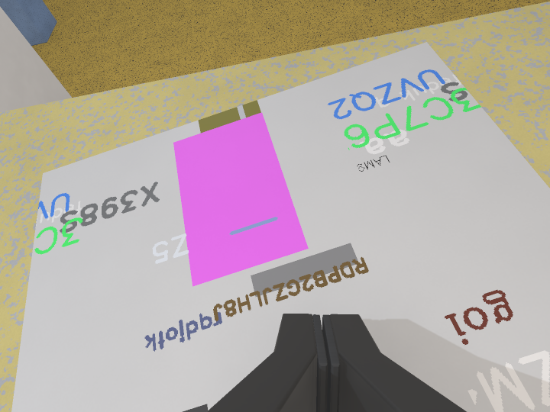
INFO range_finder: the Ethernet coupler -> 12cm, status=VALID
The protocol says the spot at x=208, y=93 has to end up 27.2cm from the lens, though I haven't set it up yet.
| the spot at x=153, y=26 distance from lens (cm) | 164 |
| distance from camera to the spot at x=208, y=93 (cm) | 22.8 |
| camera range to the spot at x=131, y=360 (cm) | 15.1 |
